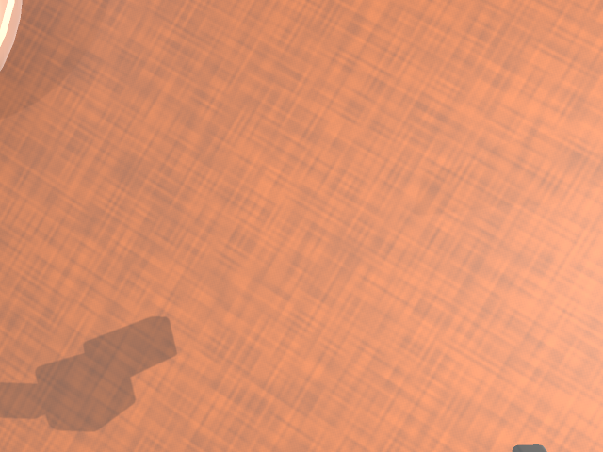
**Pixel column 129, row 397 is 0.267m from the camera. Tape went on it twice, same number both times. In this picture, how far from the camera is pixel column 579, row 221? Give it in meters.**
approximately 0.247m

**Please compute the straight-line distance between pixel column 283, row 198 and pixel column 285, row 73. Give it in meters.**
approximately 0.056m

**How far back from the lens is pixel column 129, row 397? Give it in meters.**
0.267m

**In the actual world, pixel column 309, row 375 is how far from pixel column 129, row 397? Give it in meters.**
approximately 0.083m

